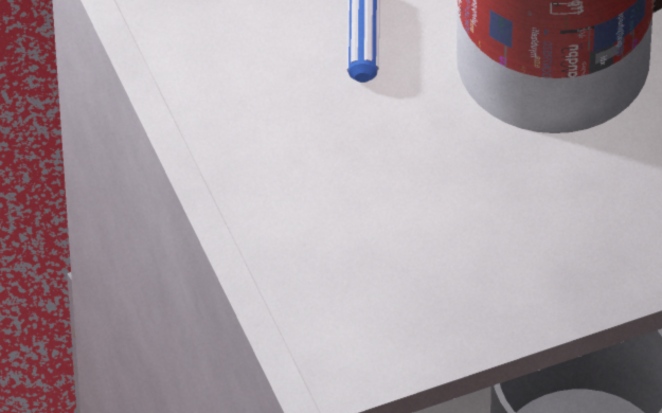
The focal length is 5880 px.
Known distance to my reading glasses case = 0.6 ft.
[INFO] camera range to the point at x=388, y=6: 8.8 ft
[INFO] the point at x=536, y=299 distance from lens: 8.5 ft
